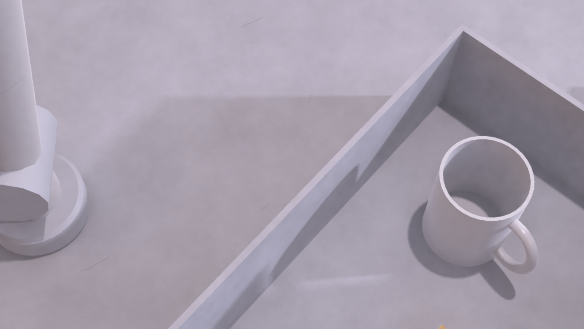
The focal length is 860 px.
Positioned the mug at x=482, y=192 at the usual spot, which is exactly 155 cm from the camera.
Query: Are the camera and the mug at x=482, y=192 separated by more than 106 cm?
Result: yep
